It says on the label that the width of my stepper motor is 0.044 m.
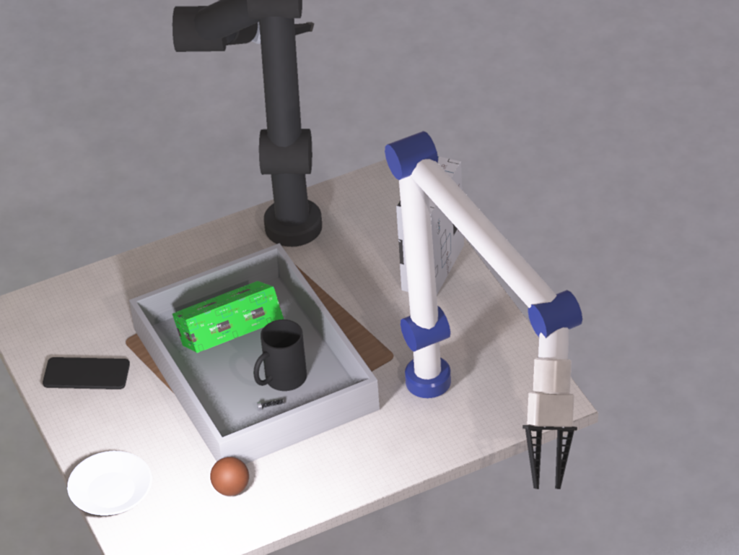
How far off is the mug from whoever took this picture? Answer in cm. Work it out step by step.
Actual size ≈ 7.9 cm
Edges: (260, 355), (304, 355)
Apparent size = 304 − 260 = 44 px
Focal length ≈ 2390 px
Distance from the camera = focal length × actual size ÷ apparent size = 2390 × 7.9 ÷ 44 = 429.1 cm
